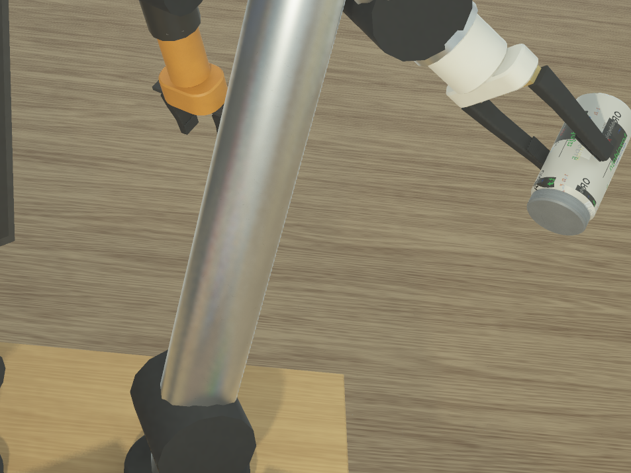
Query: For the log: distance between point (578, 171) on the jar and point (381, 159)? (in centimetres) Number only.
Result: 237.1
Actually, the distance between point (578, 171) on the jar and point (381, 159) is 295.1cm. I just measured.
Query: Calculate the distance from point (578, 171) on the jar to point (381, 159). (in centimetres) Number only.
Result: 295.1
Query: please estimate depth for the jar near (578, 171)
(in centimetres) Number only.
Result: 139.6
